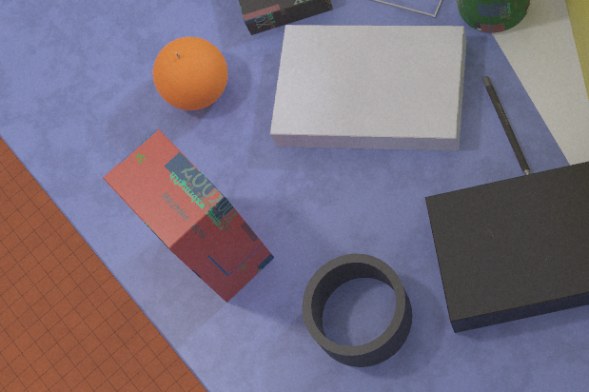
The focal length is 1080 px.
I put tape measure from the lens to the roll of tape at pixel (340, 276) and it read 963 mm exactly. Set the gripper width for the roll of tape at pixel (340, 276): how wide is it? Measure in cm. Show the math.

Distance from the camera = 96.3 cm (from the question)
Edges: (318, 269), (398, 349)
Size in pixels = √((398 - 318)² + (349 - 269)²) = 113 px
Real size = distance from the camera · size in pixels / focal length = 96.3 · 113 / 1080 = 10.1 cm
